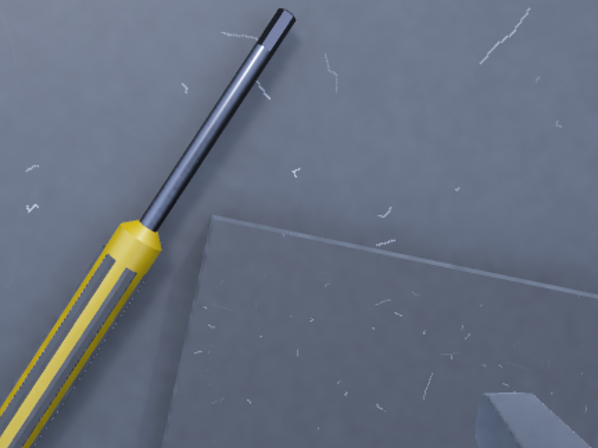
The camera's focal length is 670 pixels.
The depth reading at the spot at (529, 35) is 7 in.
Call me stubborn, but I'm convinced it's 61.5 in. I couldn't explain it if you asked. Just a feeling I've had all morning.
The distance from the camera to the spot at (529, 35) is 7 in.
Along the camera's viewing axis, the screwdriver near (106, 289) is 6 in out.
